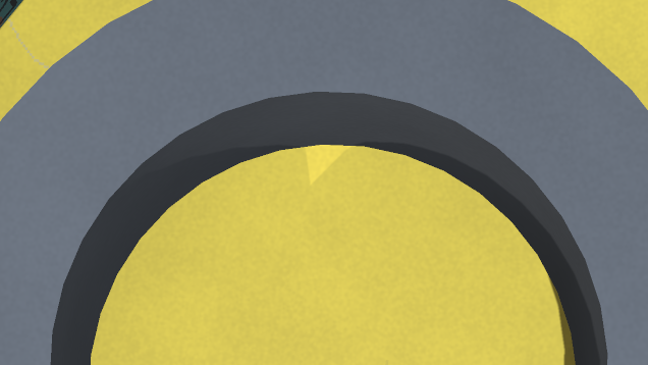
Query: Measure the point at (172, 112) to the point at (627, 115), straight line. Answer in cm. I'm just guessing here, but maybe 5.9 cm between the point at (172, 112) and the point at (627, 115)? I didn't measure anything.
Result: roughly 6.3 cm
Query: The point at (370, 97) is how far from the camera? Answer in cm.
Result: 34 cm, roughly.
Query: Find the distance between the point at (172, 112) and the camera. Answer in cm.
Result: Depth: 33.8 cm.
